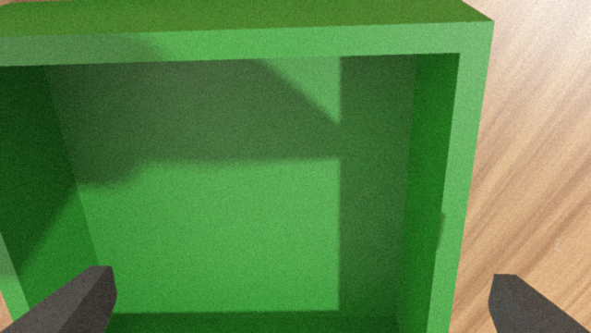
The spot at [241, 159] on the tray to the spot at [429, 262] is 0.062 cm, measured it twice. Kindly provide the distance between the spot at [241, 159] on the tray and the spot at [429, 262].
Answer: Roughly 0.062 m. The 0.062 cm figure must have the wrong number or unit.
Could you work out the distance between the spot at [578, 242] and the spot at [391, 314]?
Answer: 0.068 m
